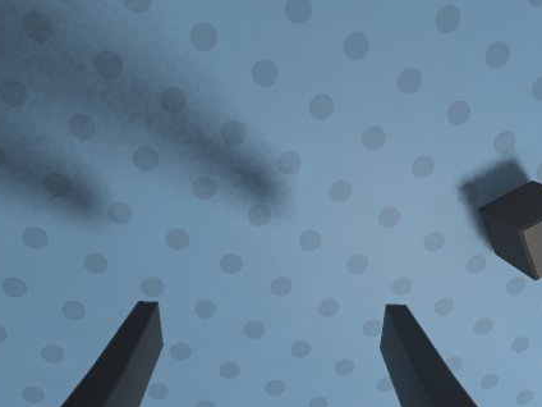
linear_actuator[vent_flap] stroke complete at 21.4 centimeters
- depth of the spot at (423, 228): 15.2 centimeters.
